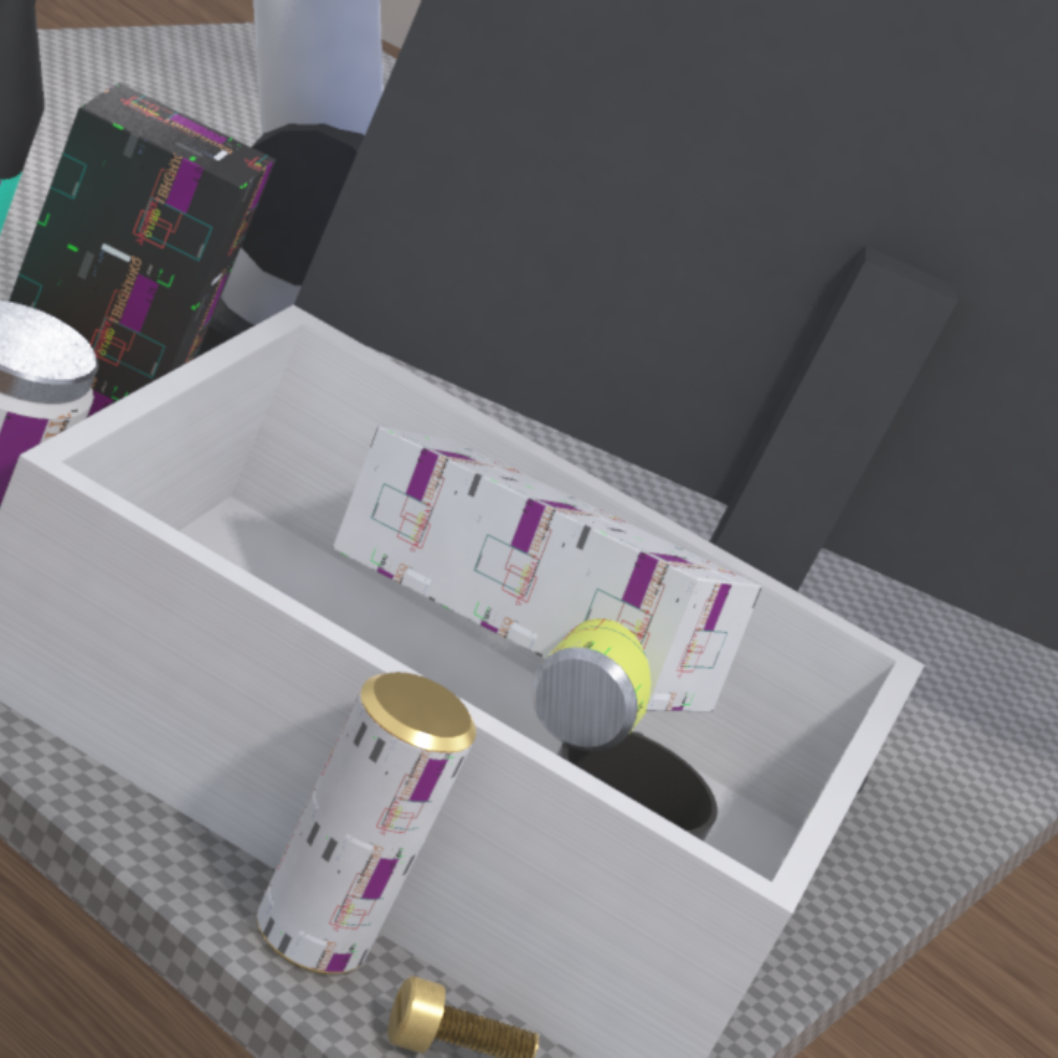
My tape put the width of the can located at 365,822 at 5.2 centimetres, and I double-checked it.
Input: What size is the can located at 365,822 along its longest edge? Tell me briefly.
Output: 14.2 centimetres end to end.
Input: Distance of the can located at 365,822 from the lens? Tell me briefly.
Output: 107.5 centimetres from the camera.
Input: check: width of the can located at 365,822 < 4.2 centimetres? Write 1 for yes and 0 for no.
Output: 0
